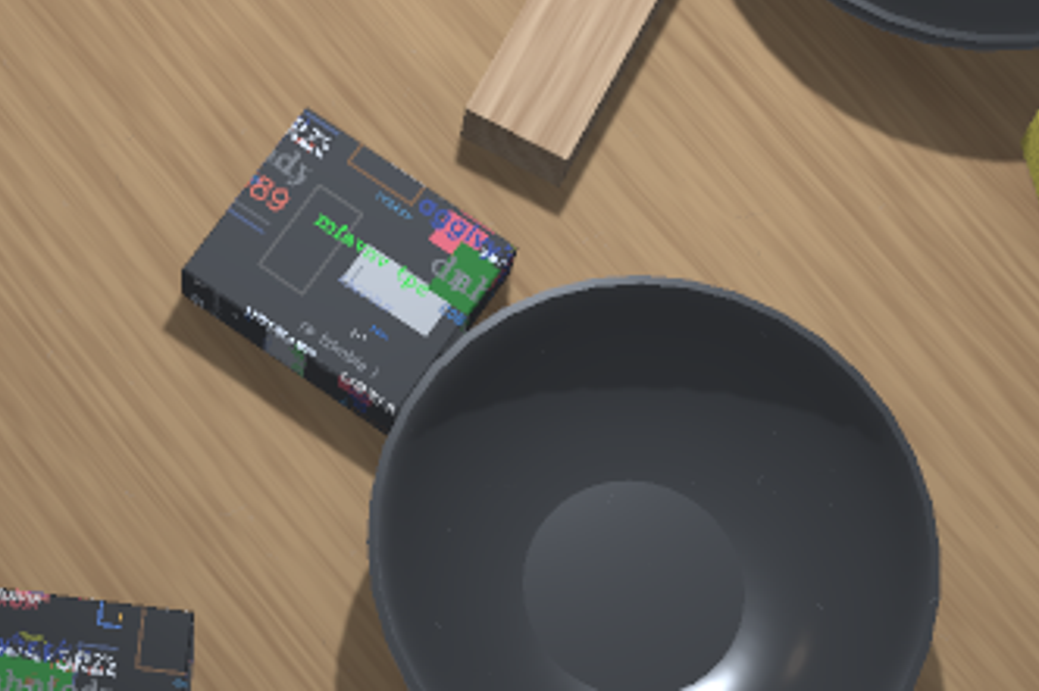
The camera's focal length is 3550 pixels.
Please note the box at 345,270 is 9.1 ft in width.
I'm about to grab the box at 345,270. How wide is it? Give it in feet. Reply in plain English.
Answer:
It looks closer to 0.3 ft, so I'd double-check that 9.1 ft.
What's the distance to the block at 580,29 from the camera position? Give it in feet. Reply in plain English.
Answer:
4.2 ft, roughly.
